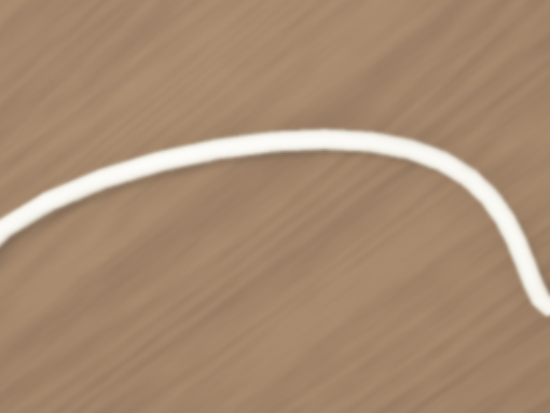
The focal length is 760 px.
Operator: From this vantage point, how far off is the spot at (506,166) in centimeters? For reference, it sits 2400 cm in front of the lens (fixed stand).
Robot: Roughly 23.1 cm. The 2400 cm figure must have the wrong number or unit.
